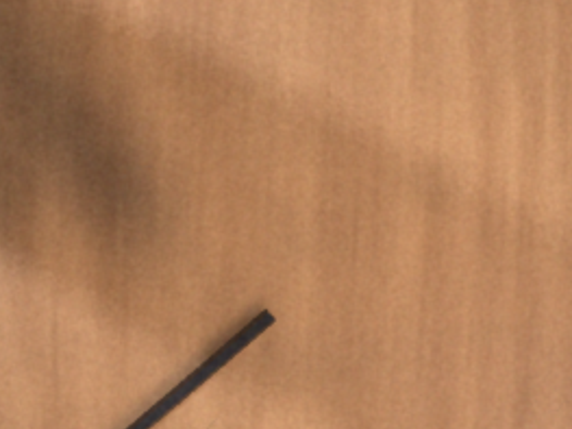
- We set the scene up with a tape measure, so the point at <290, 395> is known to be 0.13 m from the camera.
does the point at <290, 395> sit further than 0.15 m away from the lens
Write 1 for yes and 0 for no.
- 0
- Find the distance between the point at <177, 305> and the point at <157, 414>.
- approximately 0.02 m
